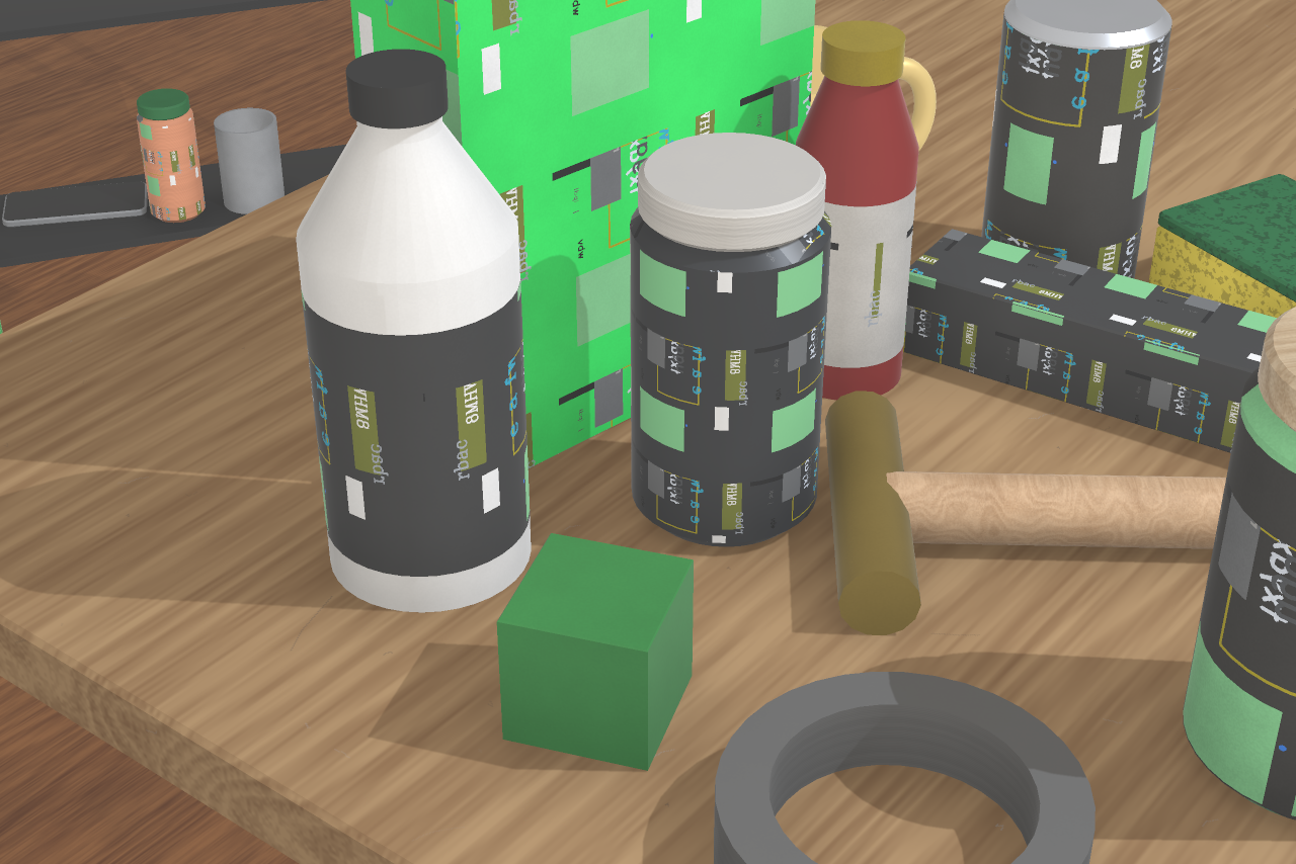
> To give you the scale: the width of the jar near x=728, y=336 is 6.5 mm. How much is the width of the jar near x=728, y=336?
About 6.5 cm, going by the photo. Is 6.5 mm a typo?
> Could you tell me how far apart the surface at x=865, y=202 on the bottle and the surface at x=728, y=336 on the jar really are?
approx 11.5 cm
